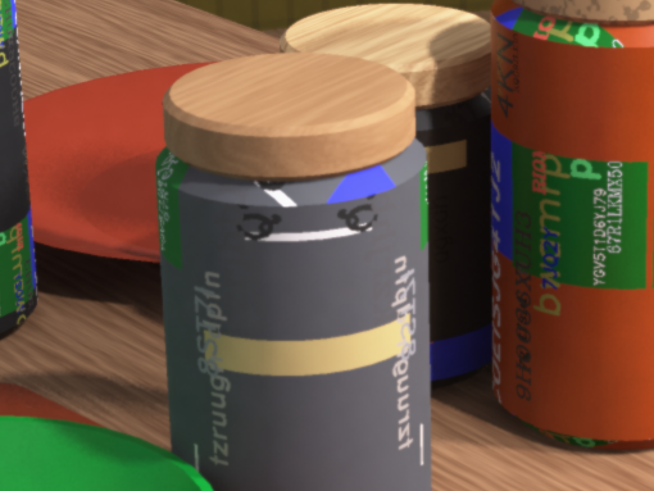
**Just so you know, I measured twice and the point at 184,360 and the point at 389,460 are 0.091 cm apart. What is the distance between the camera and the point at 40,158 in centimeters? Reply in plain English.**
About 101.6 cm.

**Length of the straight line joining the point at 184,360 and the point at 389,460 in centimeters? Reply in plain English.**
0.091 cm can't be right. It looks like about 6.2 cm.

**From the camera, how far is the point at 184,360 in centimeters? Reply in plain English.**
The point at 184,360 sits about 71 cm away.

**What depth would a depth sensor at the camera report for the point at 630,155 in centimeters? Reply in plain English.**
The point at 630,155 sits about 74.7 cm away.

